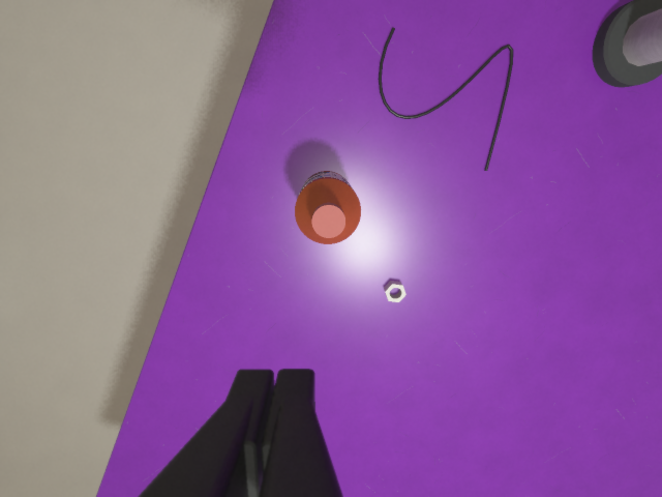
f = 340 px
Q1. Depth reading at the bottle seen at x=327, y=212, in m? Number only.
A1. 0.303

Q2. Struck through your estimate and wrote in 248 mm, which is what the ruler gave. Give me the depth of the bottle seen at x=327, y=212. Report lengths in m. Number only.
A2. 0.248

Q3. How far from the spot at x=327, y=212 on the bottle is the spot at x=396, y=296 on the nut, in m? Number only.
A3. 0.184

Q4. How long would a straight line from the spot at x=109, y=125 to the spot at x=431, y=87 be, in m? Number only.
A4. 0.986

